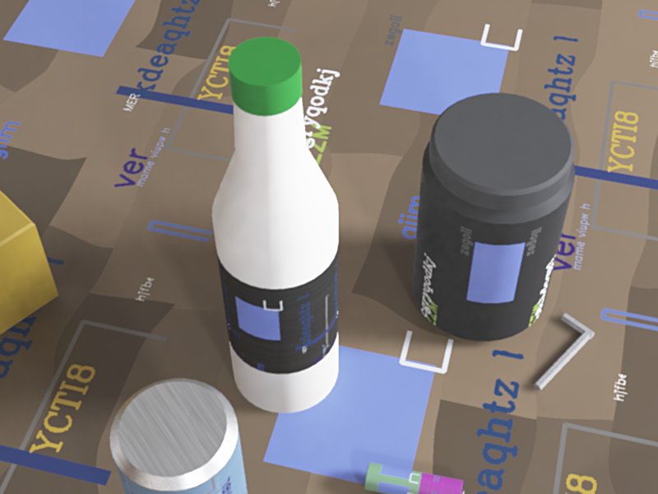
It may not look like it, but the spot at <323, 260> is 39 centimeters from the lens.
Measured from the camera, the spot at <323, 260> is 39 centimeters away.
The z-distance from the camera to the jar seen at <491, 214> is 41.2 centimeters.
